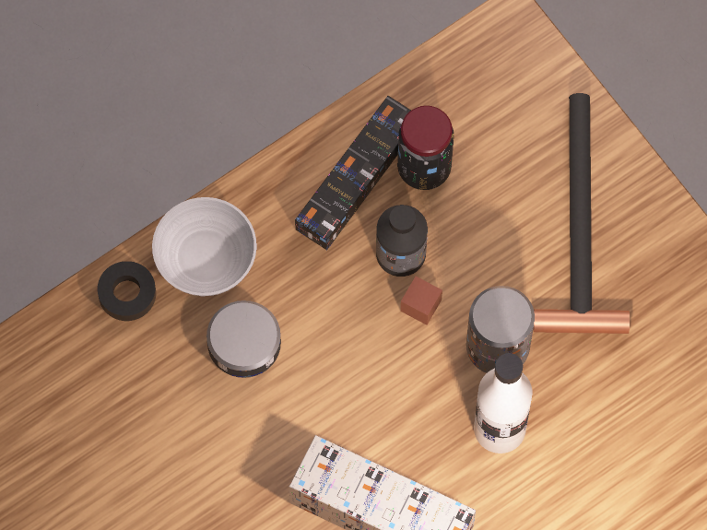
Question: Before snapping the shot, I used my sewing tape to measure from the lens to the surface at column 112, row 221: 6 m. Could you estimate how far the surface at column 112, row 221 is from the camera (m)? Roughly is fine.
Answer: The camera is 6 m from the surface at column 112, row 221.

